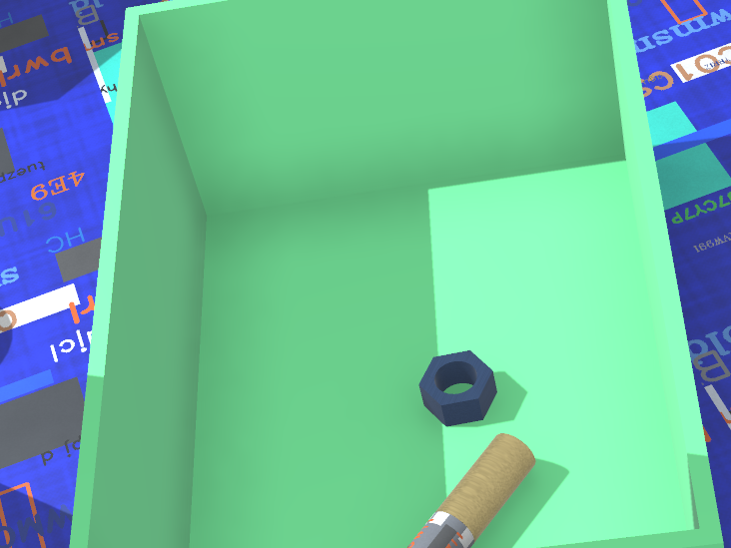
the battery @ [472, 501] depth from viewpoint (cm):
72.1
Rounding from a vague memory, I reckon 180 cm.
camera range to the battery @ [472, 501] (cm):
72.1
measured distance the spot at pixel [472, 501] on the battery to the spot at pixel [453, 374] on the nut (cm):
7.4
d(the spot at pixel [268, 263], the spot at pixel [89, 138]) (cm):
13.9
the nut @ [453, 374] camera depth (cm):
78.1
